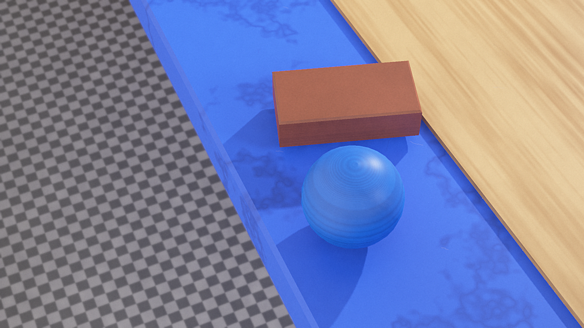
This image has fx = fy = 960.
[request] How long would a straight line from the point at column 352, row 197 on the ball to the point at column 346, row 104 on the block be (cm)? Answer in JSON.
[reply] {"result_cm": 6.4}
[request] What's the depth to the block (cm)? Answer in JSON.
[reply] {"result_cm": 40.1}
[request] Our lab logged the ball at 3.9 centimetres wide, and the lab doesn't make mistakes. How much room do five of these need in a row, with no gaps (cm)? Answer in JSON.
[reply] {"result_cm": 19.5}
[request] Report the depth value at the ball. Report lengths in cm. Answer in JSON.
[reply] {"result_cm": 35.3}
